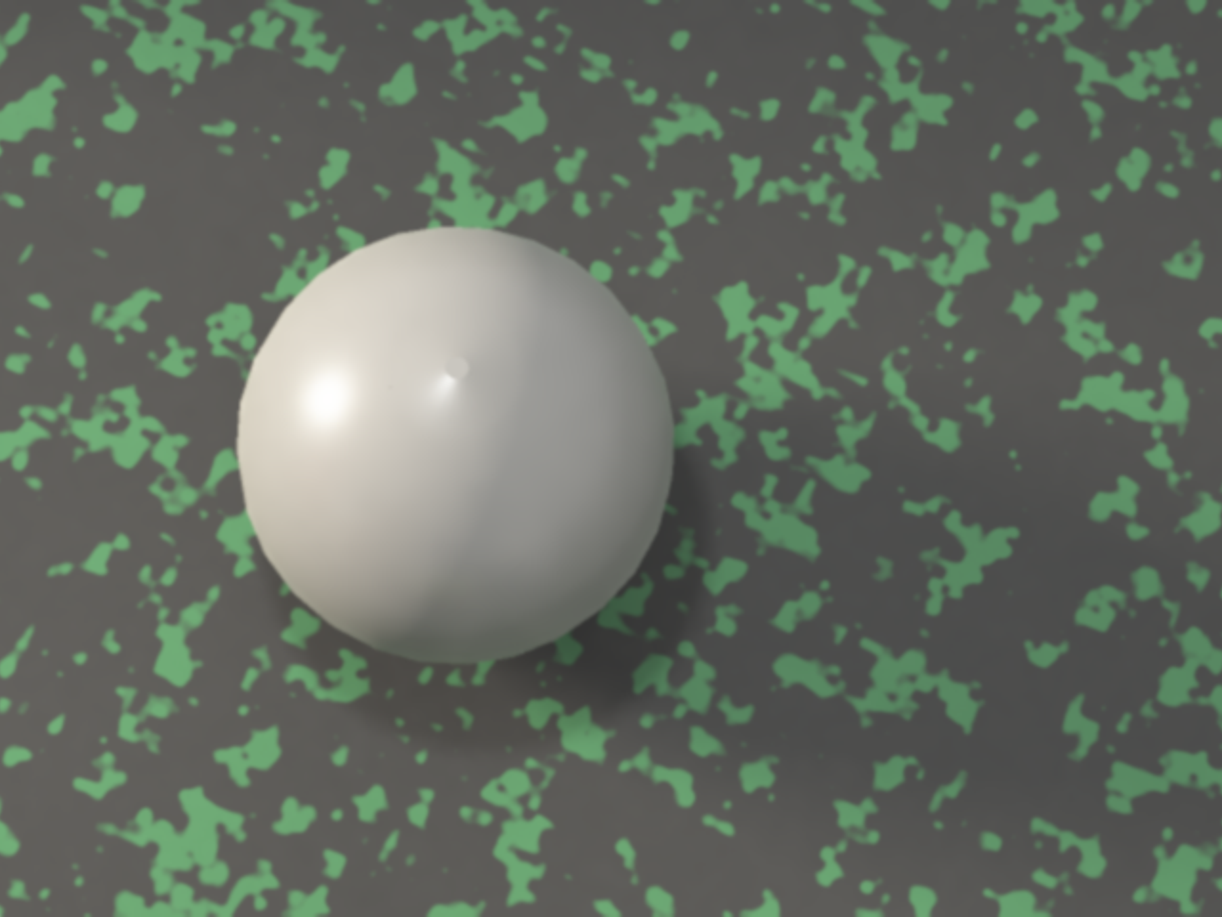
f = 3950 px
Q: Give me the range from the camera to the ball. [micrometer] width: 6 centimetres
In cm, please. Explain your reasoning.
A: Physical span ≈ 6.0 cm (your figure)
Endpoints: (244, 480), (669, 409)
Apparent span = √((669 − 244)² + (480 − 409)²) = 431 px
Depth = focal length × physical span / apparent span = 3950 × 6.0 / 431 = 55.0 cm
